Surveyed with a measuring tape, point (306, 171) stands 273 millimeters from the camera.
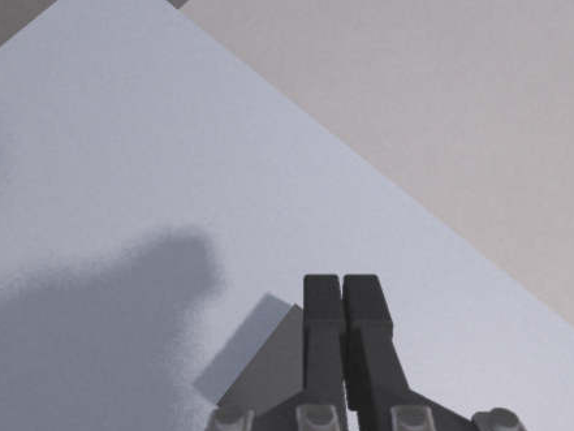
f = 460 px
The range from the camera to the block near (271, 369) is 216 millimeters.
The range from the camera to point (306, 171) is 273 millimeters.
